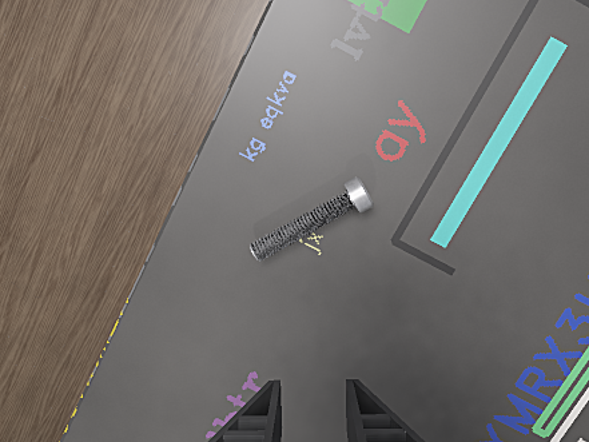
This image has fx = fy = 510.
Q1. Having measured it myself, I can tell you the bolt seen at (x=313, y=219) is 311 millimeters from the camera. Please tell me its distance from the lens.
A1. 311 millimeters

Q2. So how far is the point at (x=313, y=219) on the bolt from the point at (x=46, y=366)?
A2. roughly 1478 millimeters

